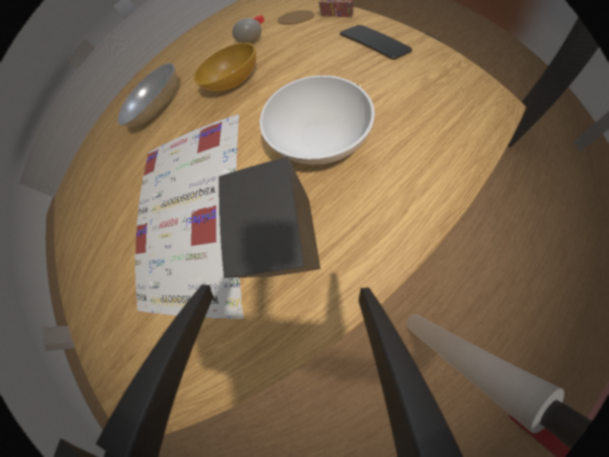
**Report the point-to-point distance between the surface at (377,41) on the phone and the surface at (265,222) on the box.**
About 40.7 cm.

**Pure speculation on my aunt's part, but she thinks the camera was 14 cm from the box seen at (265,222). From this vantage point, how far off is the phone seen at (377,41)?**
About 28 cm.

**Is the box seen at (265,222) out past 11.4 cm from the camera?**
Yes.

